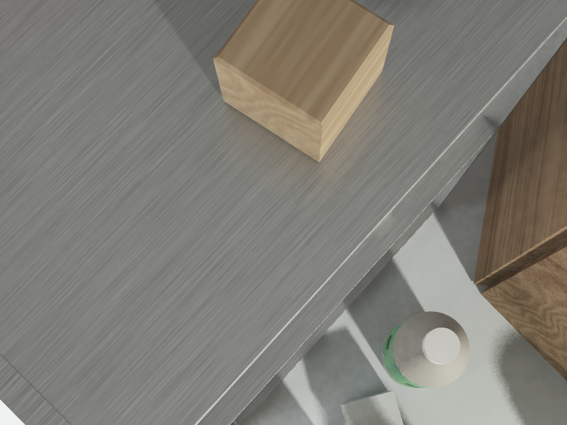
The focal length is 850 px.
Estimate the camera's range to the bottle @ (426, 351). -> Looks like 707 mm.
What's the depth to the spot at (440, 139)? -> 339 mm or so.
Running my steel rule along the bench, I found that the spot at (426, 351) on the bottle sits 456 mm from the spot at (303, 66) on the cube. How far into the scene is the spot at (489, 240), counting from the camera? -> It's 853 mm away.
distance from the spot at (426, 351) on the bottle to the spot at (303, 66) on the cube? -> It comes to 456 mm.
